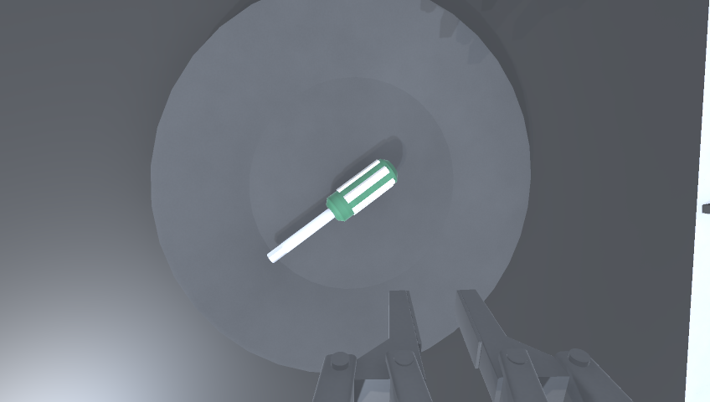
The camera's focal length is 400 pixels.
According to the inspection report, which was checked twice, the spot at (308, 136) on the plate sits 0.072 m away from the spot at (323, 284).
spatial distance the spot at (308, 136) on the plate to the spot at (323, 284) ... 0.072 m
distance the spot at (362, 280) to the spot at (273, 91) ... 0.1 m
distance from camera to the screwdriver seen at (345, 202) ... 0.18 m
